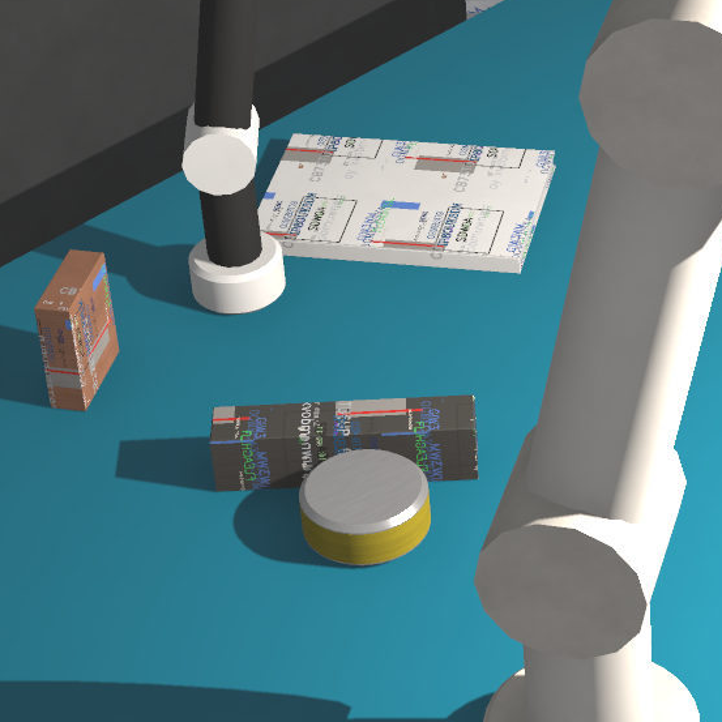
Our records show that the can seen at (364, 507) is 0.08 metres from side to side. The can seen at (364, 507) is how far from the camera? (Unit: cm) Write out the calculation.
Actual span = 8.0 cm (as stated)
Endpoints: (300, 507), (428, 507)
Apparent span = 428 - 300 = 128 px
Focal length: about 2980 px
Distance from the camera = focal length * actual span / apparent span = 2980 * 8.0 / 128 = 186.2 cm
